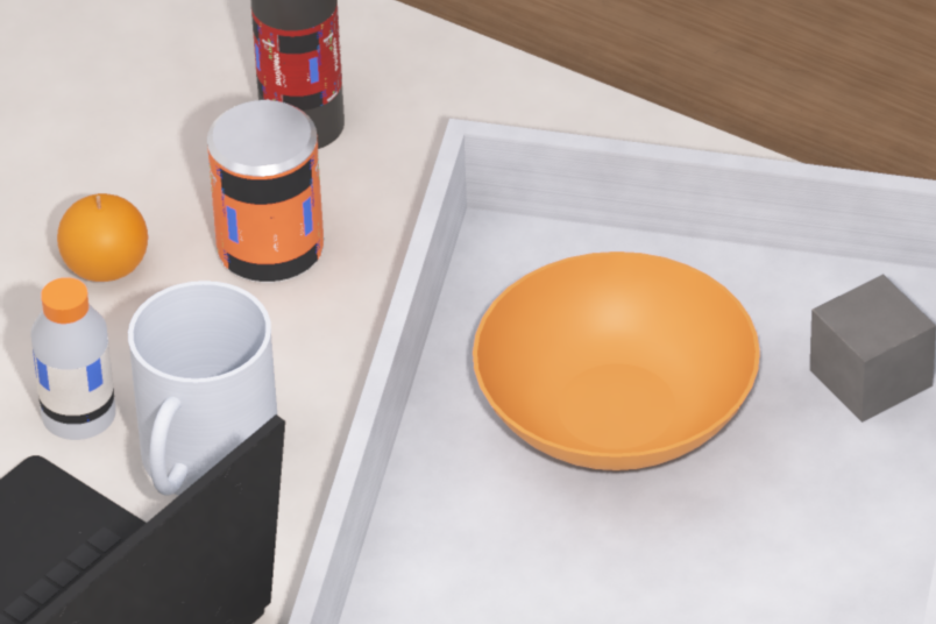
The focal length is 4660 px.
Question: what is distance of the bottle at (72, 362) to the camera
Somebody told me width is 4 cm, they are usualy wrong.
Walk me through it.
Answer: Actual span ≈ 4.9 cm
Opposite edges: (34, 363), (109, 354)
Span in the image = √((109 - 34)² + (363 - 354)²) = 76 px
Distance = focal length · actual span / span in the image = 4660 · 4.9 / 76 = 300.4 cm
